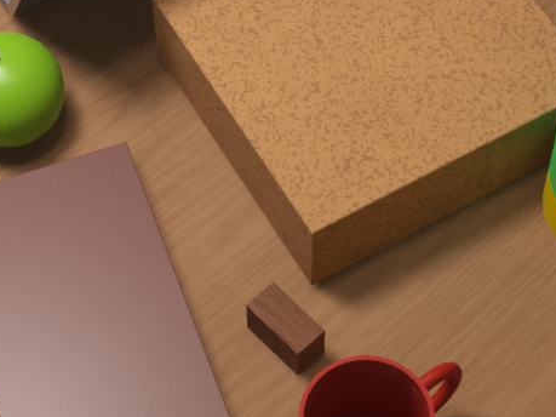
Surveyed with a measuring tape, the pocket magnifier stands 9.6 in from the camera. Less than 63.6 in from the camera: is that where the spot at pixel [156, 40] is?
Yes
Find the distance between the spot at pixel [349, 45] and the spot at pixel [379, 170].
Looks like 4 in.
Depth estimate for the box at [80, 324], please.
Looks like 46.2 in.
